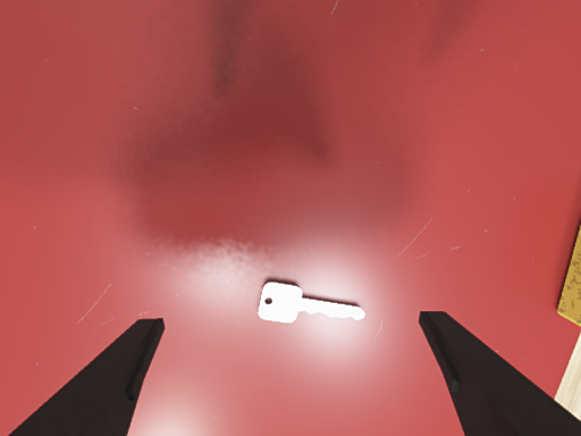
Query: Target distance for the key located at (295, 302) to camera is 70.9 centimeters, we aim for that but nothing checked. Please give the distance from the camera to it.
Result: 17.5 centimeters.
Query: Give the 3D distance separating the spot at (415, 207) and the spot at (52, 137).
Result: 16 centimeters.
